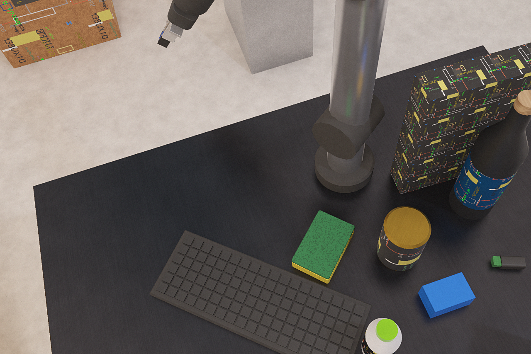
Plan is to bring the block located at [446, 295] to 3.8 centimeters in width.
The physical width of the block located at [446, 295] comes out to 5.1 centimeters.
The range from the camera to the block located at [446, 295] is 83.5 centimeters.
